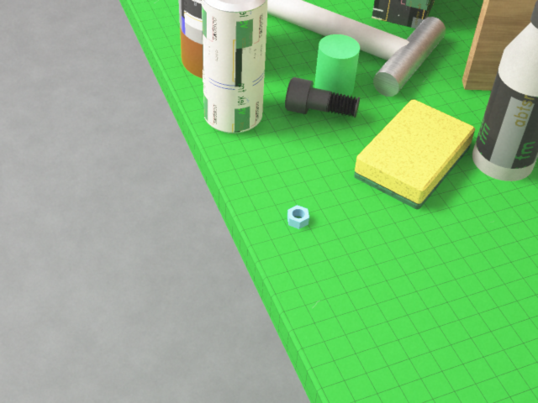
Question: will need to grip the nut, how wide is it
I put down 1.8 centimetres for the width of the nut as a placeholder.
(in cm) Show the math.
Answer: Depth ≈ 64.8 cm
Edges: (287, 217), (308, 217)
Apparent span = 308 − 287 = 21 px
Focal length ≈ 810 px
Physical span = depth × apparent span ÷ focal length = 64.8 × 21 ÷ 810 = 1.7 cm
